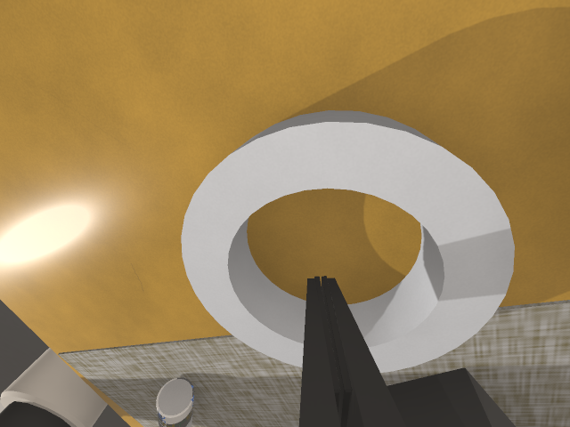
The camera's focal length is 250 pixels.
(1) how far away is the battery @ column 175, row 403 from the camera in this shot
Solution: 180 millimeters
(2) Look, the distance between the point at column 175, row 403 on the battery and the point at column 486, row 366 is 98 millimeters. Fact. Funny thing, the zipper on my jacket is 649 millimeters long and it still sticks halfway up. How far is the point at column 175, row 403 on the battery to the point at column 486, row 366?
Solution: 98 millimeters
